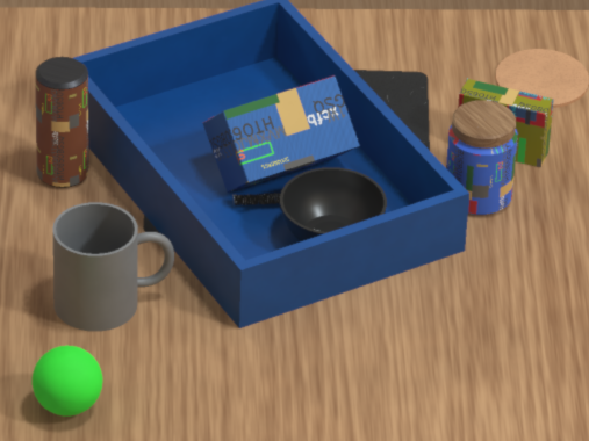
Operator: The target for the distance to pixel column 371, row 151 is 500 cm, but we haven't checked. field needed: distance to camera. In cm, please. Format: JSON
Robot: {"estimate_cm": 389}
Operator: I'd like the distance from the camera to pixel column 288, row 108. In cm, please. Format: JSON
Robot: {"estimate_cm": 382}
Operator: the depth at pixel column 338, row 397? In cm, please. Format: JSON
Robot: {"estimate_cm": 362}
